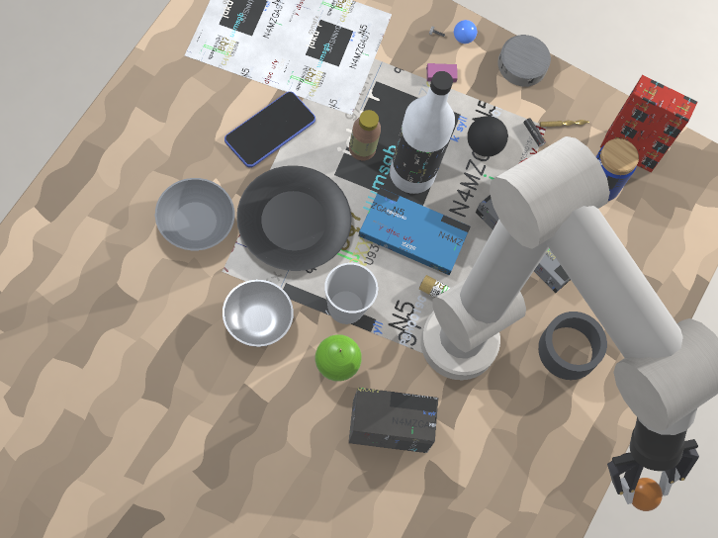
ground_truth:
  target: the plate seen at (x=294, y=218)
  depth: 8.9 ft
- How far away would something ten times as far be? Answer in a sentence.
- It works out to 89 ft.
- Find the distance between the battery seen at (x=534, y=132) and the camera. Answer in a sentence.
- It's 9.3 ft away.
